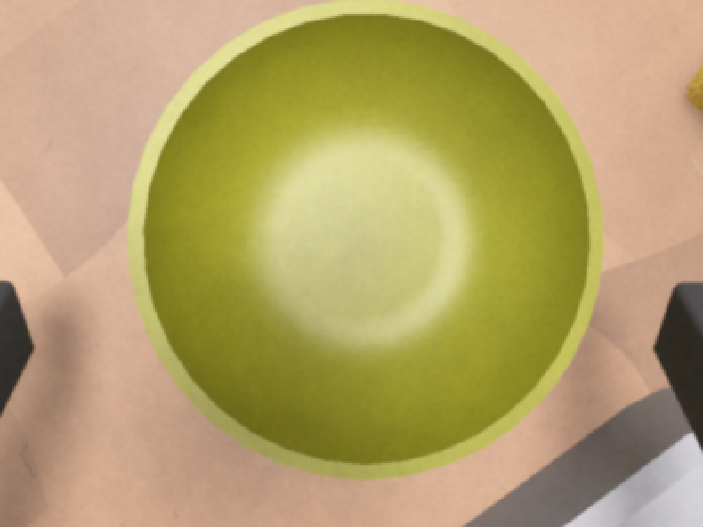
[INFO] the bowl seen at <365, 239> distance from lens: 17 centimetres
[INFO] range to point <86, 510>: 17 centimetres
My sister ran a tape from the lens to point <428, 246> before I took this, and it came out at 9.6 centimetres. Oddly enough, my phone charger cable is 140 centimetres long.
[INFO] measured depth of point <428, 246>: 9.6 centimetres
